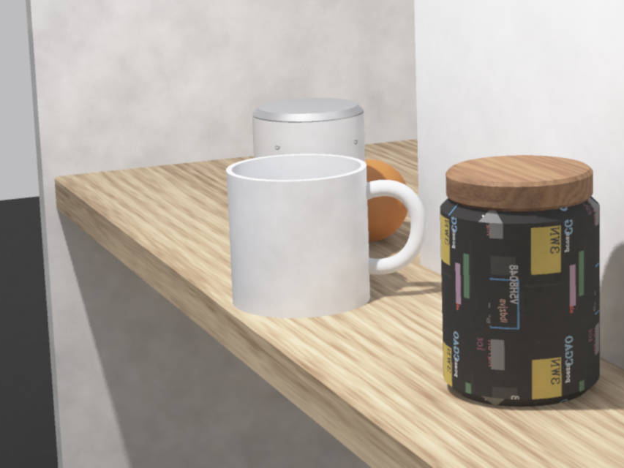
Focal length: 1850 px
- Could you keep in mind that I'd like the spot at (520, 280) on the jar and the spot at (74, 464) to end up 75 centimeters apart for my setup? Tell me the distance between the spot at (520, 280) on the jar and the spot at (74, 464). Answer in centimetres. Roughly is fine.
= 81
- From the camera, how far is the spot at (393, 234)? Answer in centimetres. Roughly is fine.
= 133
